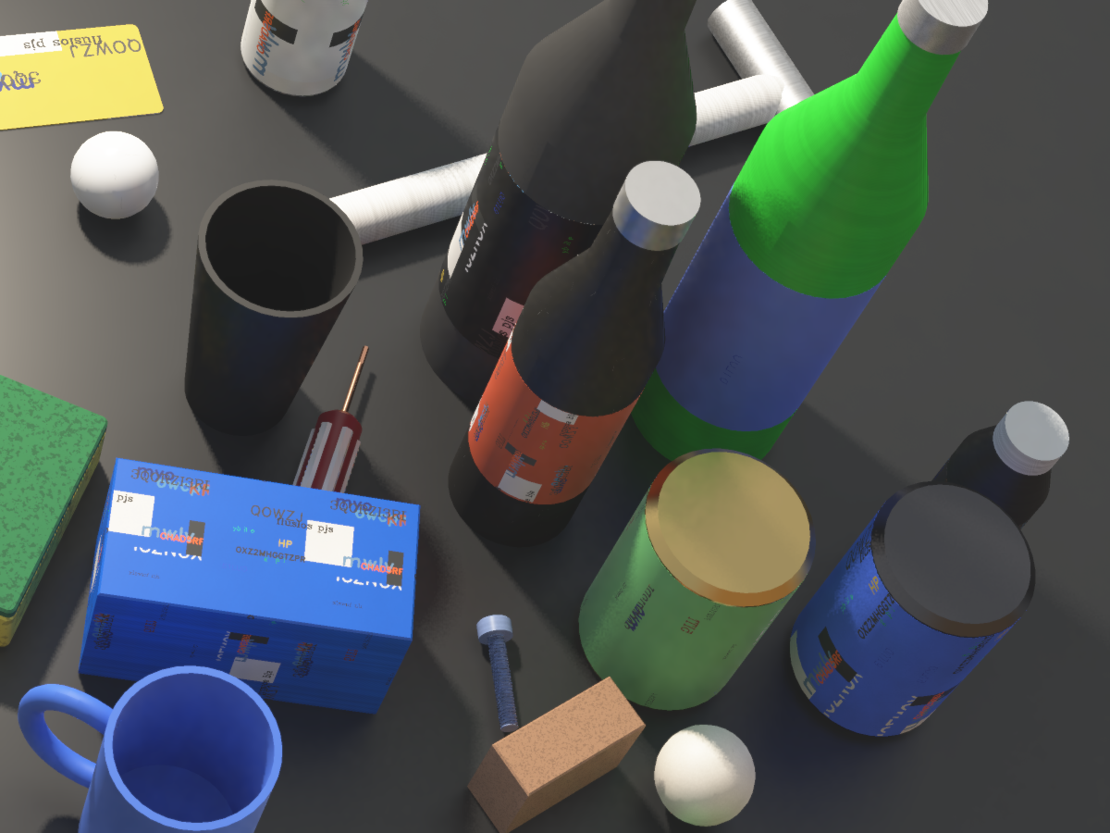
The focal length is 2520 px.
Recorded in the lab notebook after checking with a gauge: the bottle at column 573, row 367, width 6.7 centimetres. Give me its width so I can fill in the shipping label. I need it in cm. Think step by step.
Physical span ≈ 6.7 cm, as given
So the width is 6.7 cm.
